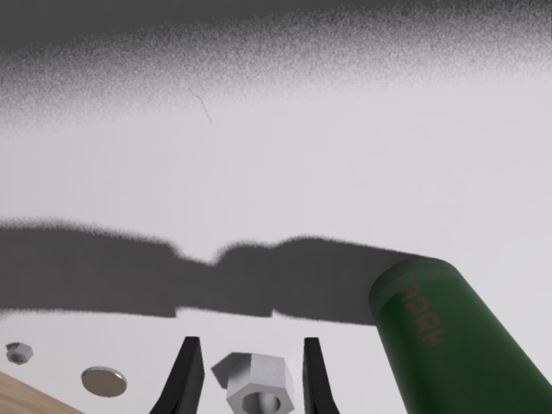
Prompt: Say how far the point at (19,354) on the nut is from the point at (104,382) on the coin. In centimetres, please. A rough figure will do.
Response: about 5 centimeters

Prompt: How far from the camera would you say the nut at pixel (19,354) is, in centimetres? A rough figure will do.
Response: about 17 centimeters

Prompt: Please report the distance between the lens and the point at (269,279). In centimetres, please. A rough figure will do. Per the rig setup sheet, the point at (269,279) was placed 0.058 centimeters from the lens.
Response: It looks closer to 15 centimeters, so I'd double-check that 0.058 centimeters.

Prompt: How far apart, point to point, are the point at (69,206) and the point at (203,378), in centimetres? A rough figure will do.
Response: about 9 centimeters

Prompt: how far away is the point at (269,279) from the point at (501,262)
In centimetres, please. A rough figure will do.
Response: about 11 centimeters

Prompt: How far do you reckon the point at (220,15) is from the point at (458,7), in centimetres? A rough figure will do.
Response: about 8 centimeters

